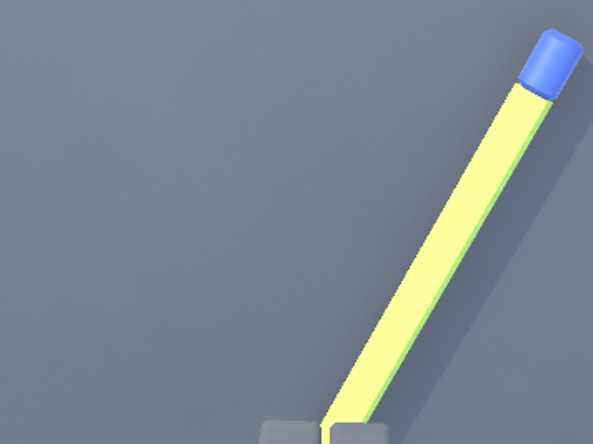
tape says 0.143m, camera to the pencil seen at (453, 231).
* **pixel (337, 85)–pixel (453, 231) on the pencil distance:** 0.025m.
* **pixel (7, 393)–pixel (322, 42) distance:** 0.069m.
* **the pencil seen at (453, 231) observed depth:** 0.143m.
